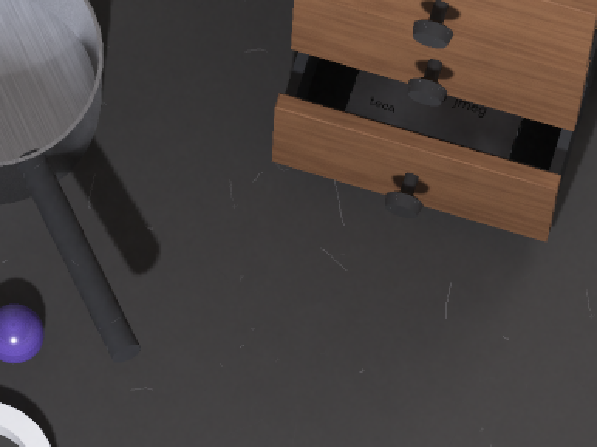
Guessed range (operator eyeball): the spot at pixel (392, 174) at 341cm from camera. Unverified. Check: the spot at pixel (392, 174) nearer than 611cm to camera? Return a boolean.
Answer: True
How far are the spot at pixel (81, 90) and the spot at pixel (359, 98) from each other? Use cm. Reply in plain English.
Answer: Straight-line distance, the spot at pixel (81, 90) to the spot at pixel (359, 98): 21cm.
